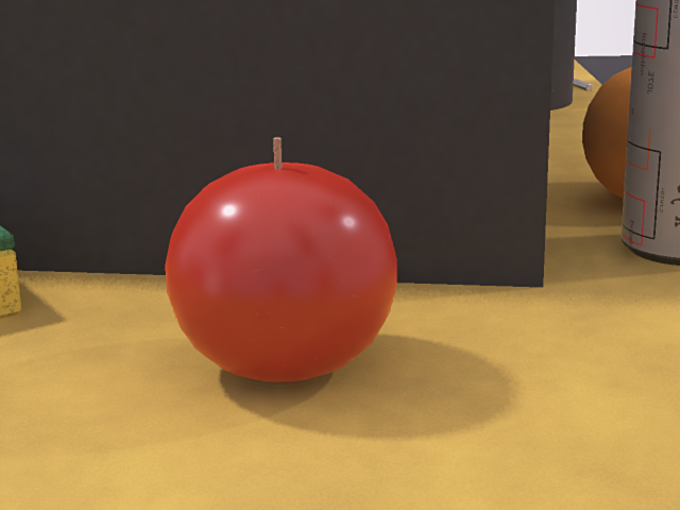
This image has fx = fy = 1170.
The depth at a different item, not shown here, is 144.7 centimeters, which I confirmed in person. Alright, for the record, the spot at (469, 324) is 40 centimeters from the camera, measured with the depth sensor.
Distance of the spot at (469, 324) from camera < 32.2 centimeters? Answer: no
